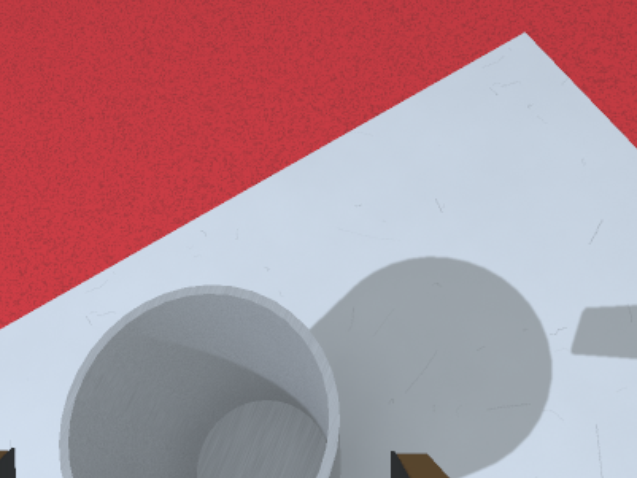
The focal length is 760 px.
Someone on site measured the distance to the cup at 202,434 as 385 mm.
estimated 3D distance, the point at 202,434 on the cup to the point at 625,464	202 mm
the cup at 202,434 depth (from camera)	385 mm
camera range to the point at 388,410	385 mm
